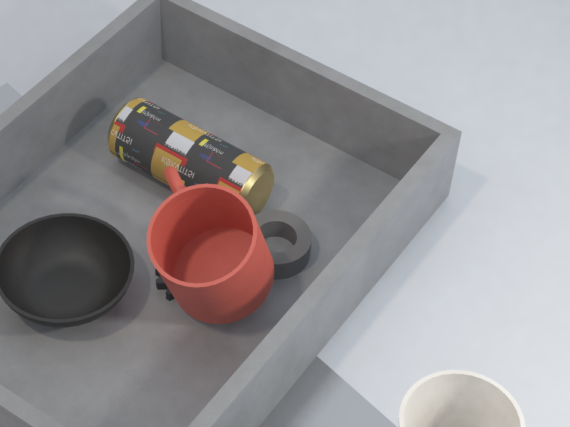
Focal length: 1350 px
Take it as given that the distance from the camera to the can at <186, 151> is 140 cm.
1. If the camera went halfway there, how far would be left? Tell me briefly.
Going by the figure you gave, it's 70 cm.
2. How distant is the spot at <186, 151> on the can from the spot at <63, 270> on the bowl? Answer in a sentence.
Between the spot at <63, 270> on the bowl and the spot at <186, 151> on the can, the distance is 17.6 cm.
